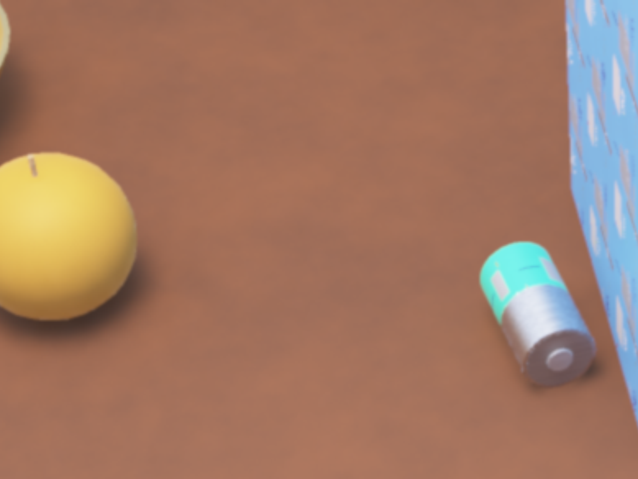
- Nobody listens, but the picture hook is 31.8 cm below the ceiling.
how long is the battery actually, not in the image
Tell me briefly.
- Approximately 6.8 cm.
